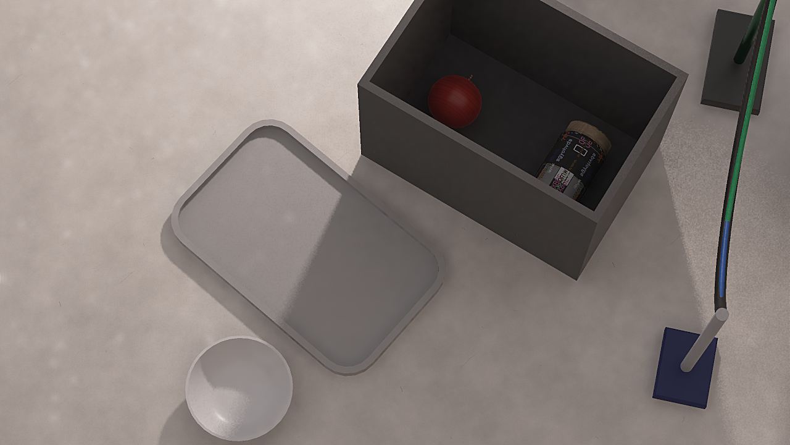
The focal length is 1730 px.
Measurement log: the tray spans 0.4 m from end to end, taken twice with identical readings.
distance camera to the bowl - 2.6 m.
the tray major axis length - 0.4 m.
